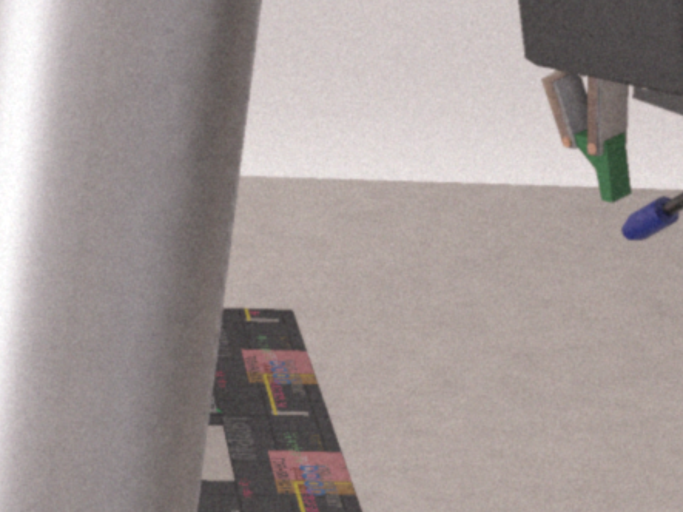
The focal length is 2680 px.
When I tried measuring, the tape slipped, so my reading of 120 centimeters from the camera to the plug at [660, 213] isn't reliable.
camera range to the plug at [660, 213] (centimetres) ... 110.1
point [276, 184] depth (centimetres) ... 546.6
